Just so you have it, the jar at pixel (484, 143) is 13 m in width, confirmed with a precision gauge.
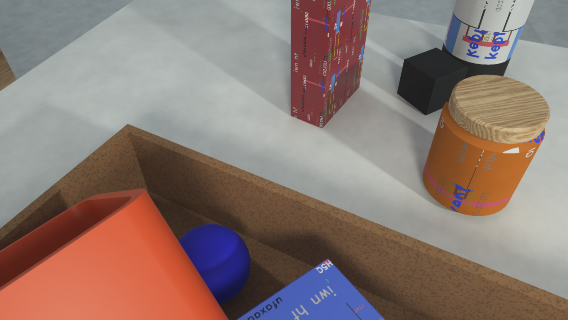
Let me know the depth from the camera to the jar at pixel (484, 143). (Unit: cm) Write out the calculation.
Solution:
13 m can't be right, so I'll go by the picture.
Real size ≈ 7.6 cm
Edge pixels: (438, 119), (526, 168)
Size in pixels = √((526 - 438)² + (168 - 119)²) = 101 px
Focal length ≈ 440 px
Depth = focal length · real size / size in pixels = 440 · 7.6 / 101 = 33.1 cm
